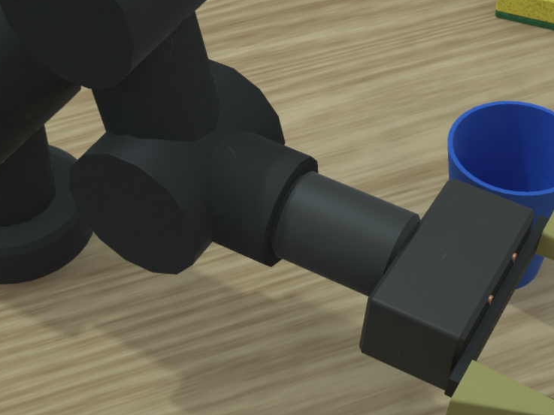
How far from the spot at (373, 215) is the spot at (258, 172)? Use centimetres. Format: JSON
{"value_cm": 6.3}
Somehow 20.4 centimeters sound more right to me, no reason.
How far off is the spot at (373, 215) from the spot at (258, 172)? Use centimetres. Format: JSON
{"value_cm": 6.3}
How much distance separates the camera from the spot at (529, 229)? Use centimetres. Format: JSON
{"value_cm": 60.9}
